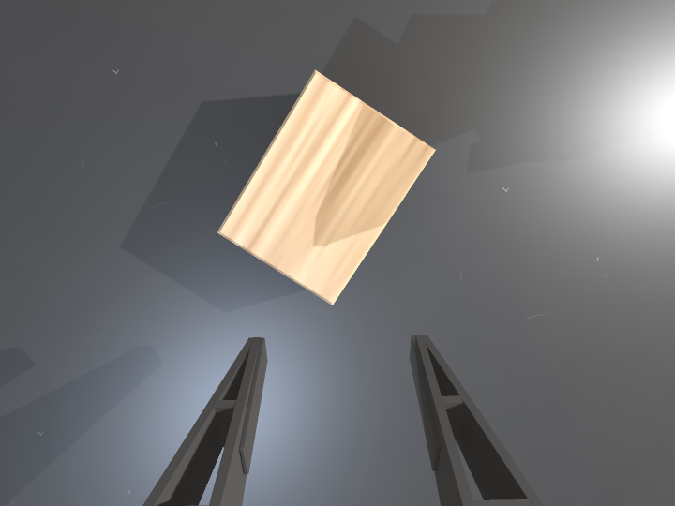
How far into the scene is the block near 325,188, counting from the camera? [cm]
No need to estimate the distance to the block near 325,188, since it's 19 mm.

19 mm can't be right. It looks like about 19.1 cm.

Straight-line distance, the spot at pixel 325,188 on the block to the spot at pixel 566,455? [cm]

19.9 cm

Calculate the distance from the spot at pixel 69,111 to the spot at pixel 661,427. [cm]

roughly 34.9 cm

